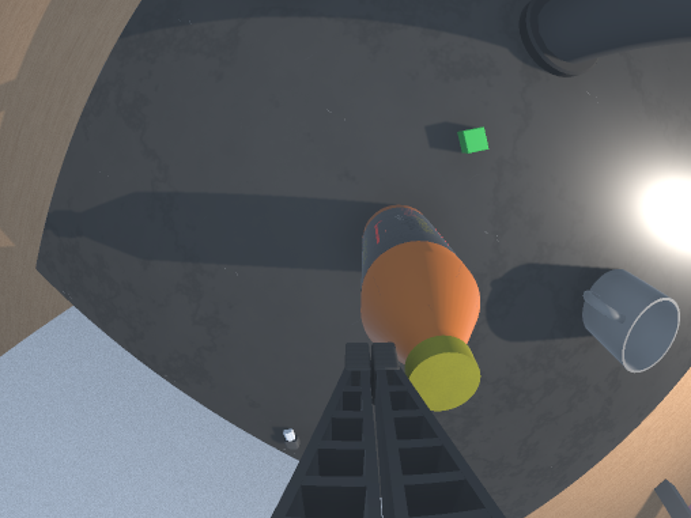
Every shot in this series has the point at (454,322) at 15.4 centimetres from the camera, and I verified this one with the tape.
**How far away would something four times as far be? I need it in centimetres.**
61.6 centimetres

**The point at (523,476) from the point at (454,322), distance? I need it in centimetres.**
about 49.5 centimetres

